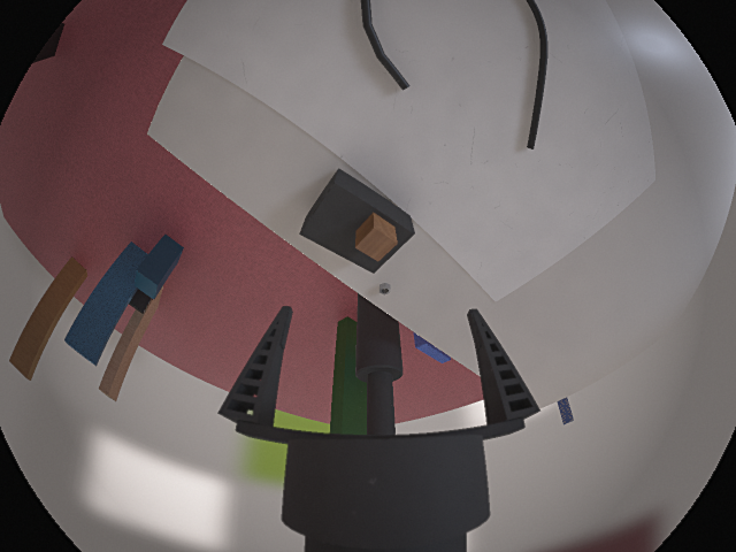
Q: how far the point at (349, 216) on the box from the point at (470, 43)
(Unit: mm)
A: 173
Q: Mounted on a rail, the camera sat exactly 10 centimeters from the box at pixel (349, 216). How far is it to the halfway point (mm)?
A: 50
